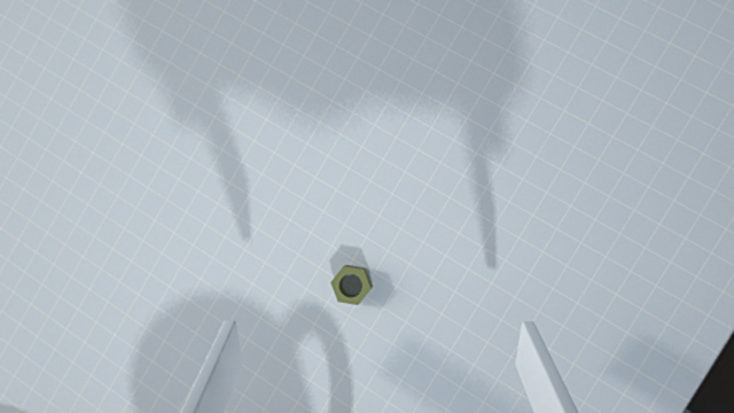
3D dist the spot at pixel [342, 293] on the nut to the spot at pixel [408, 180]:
6 cm.
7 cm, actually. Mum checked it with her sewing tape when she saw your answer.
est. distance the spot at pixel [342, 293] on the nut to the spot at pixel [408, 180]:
7 cm.
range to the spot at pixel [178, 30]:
27 cm.
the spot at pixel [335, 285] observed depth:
24 cm.
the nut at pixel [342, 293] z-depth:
24 cm.
